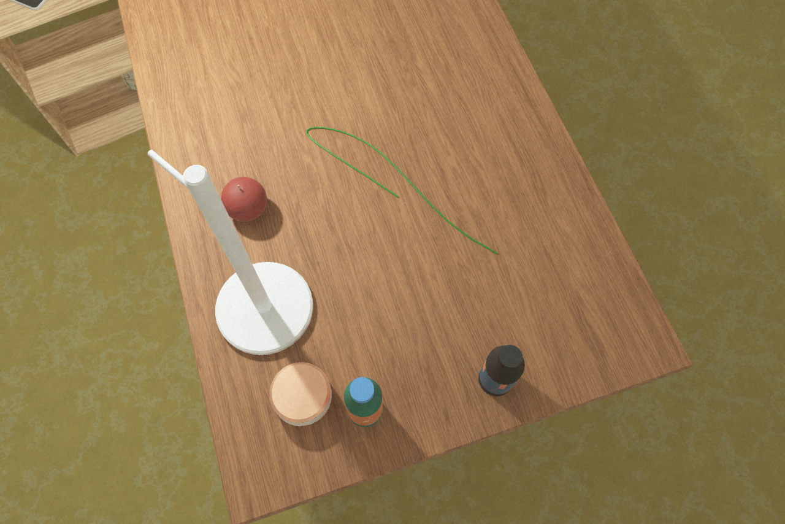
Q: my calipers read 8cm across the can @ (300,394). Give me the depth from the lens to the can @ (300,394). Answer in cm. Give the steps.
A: True size = 8.0 cm (given)
Edge pixels: (275, 411), (326, 377)
Size in pixels = √((326 - 275)² + (411 - 377)²) = 61 px
Focal length ≈ 630 px
Depth = focal length · true size / size in pixels = 630 · 8.0 / 61 = 82.6 cm
